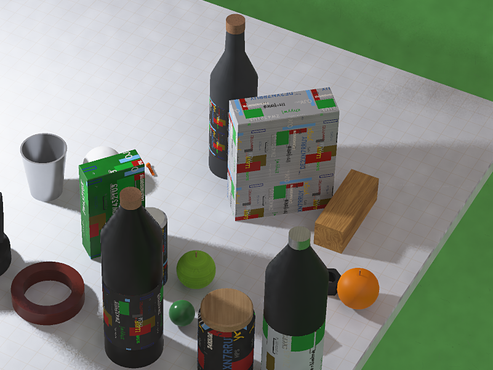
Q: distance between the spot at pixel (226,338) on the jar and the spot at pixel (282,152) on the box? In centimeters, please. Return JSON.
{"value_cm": 38}
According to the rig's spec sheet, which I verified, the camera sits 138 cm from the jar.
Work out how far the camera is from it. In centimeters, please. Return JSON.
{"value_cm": 138}
